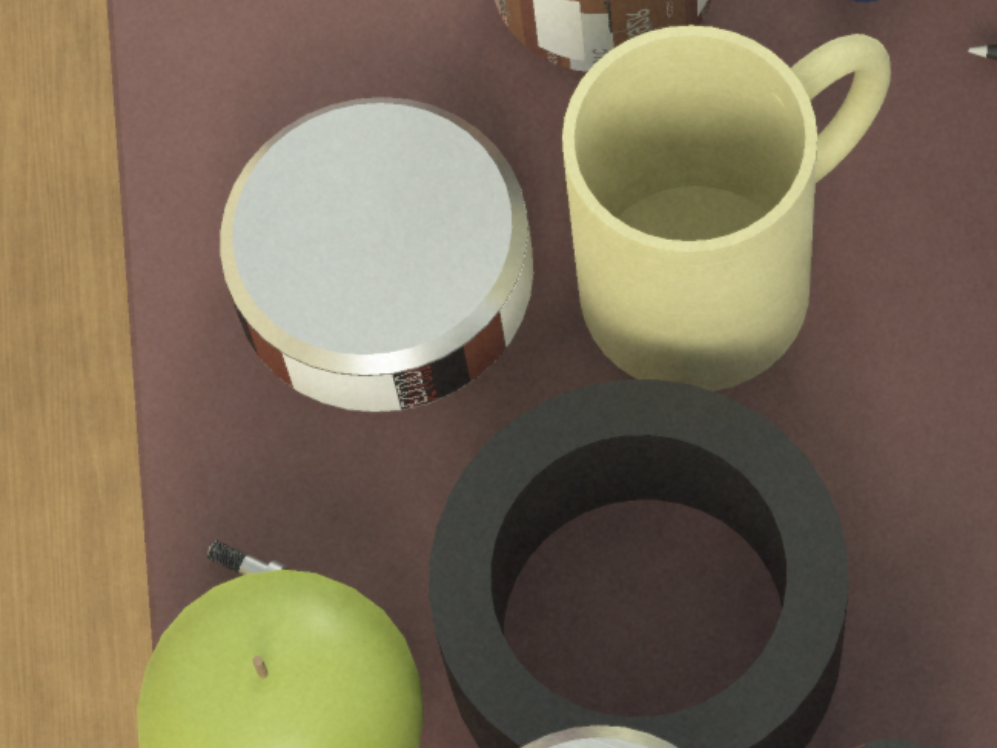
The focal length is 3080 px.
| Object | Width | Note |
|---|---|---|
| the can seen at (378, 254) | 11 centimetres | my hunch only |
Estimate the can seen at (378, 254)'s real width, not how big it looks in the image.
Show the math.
Depth ≈ 84.6 cm
Edge pixels: (228, 288), (527, 221)
Size in pixels = √((527 − 228)² + (288 − 221)²) = 306 px
Actual size = depth × size in pixels / focal length = 84.6 × 306 / 3080 = 8.4 cm
